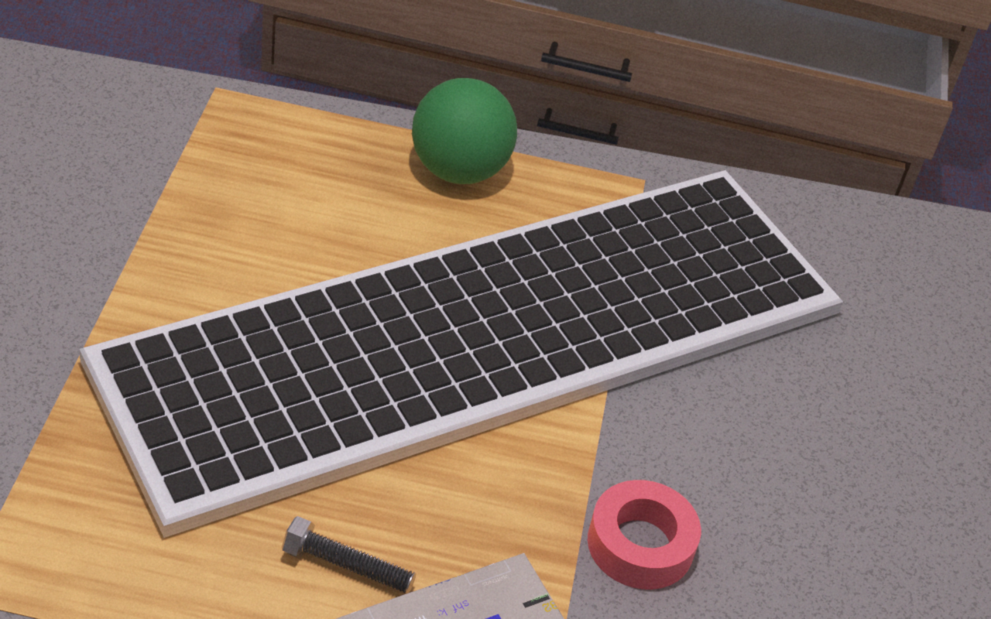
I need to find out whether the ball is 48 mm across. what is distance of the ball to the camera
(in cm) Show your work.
Real size: about 6.5 cm
Edge pixels: (412, 131), (516, 131)
Size in pixels = 516 - 412 = 104 px
Focal length: about 1630 px
Distance = focal length * real size / size in pixels = 1630 * 6.5 / 104 = 101.9 cm
